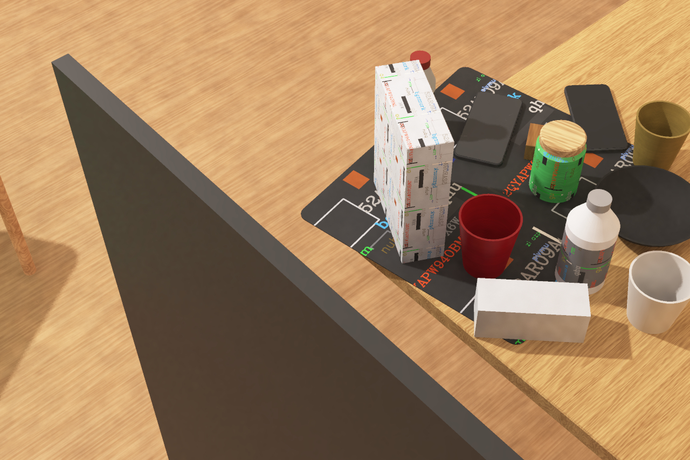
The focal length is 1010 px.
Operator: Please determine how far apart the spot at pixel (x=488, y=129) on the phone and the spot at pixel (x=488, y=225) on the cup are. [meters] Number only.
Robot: 0.23
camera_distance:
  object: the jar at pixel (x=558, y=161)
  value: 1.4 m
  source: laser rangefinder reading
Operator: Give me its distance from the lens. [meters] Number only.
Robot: 1.4
